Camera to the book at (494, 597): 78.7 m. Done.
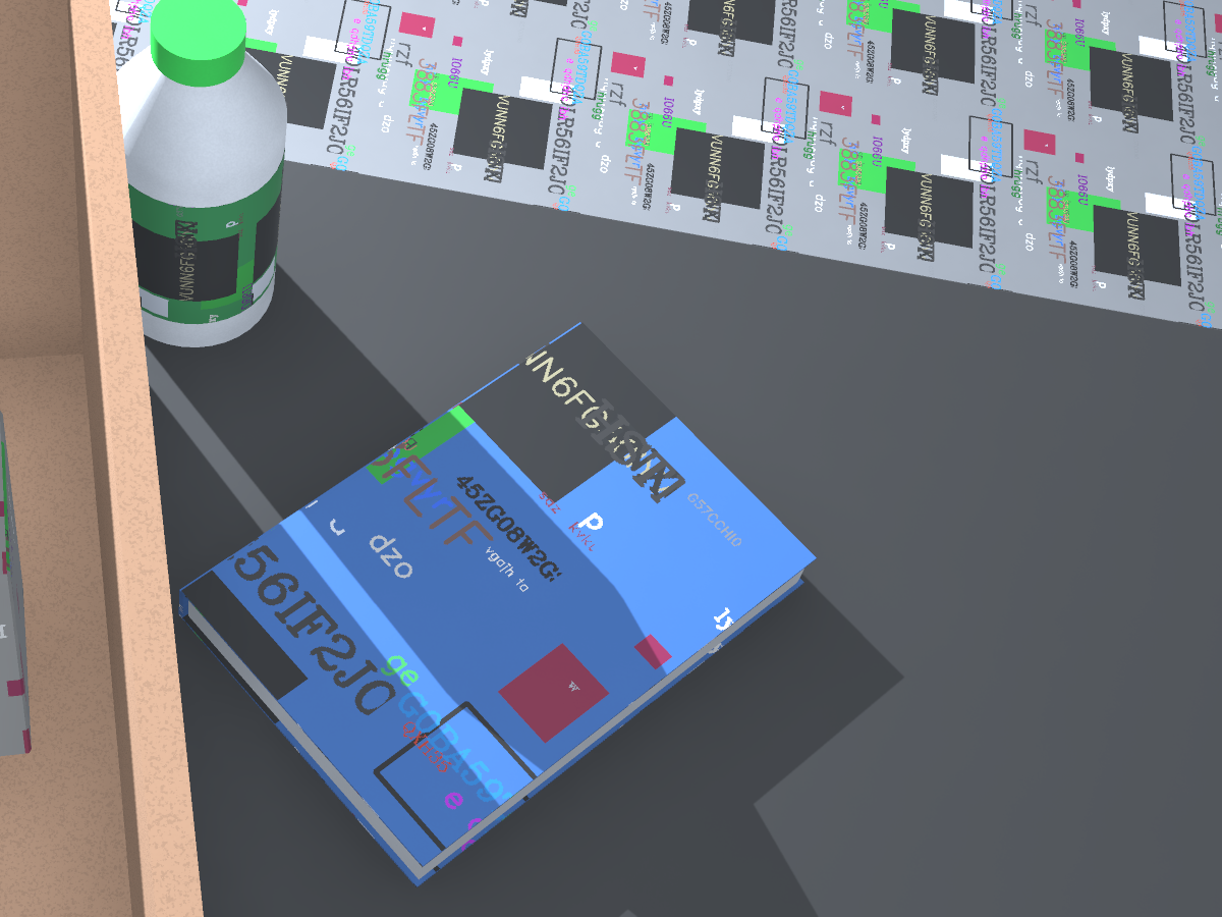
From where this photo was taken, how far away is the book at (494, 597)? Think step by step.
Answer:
78.7 m can't be right, so I'll go by the picture.
True span ≈ 12.5 cm
Endpoints: (390, 450), (612, 732)
Apparent span = √((612 − 390)² + (732 − 450)²) = 359 px
Focal length ≈ 2300 px
Distance from the camera = focal length × true span / apparent span = 2300 × 12.5 / 359 = 80.1 cm
